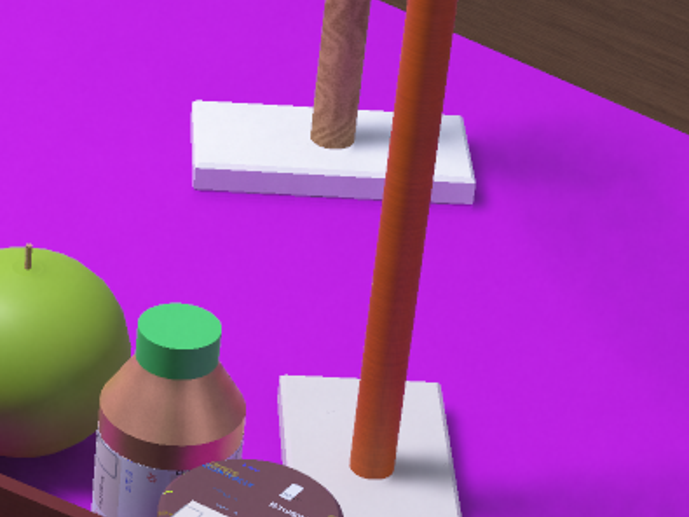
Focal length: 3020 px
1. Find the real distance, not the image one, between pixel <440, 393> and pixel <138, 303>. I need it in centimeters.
Around 14.5 cm.
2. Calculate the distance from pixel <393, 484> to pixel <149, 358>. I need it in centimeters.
Around 14.2 cm.
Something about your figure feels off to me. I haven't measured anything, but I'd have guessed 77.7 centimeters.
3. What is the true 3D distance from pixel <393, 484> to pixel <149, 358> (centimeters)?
Around 14.2 cm.
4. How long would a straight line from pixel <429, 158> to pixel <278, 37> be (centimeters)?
Around 42.2 cm.
